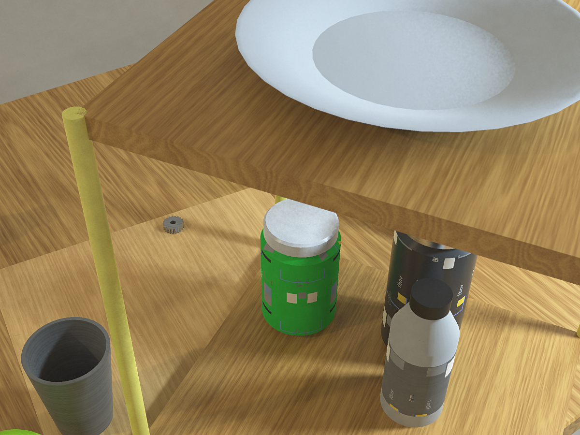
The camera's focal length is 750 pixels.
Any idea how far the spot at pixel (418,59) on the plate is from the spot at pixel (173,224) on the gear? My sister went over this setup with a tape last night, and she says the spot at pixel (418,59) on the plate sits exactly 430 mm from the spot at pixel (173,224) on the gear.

430 mm

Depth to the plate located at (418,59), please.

roughly 440 mm

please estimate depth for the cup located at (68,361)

roughly 621 mm

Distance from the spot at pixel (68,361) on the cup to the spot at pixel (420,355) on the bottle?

roughly 287 mm

